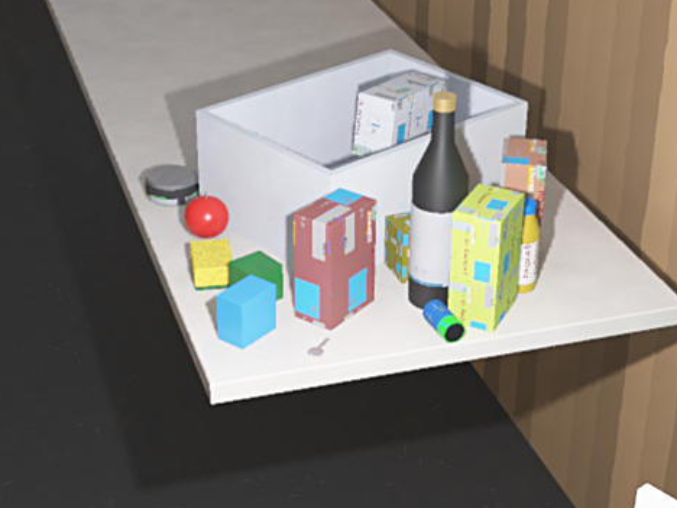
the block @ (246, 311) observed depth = 1.81 metres
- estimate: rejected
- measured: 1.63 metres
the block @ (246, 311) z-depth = 1.63 metres
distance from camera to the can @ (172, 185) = 1.96 metres
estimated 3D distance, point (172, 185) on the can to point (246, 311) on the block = 0.39 metres
